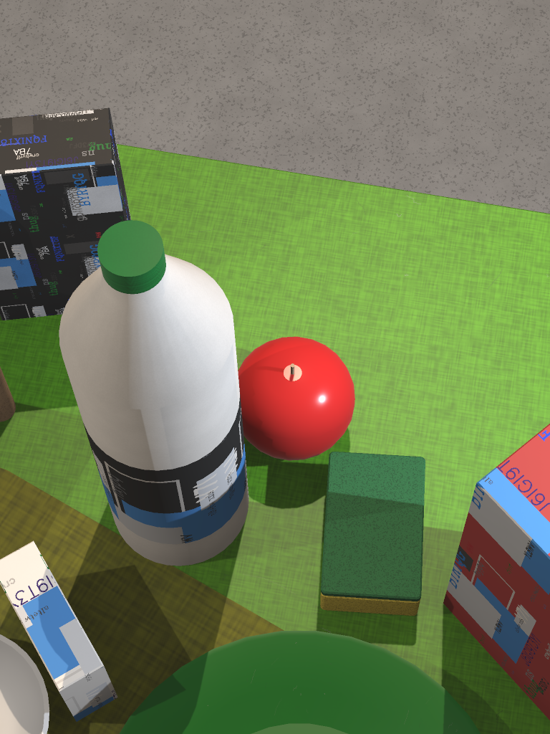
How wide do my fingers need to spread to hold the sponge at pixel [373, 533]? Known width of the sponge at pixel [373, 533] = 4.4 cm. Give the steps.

Real size ≈ 4.4 cm, as given
There's nothing to calculate: the width is 4.4 cm.
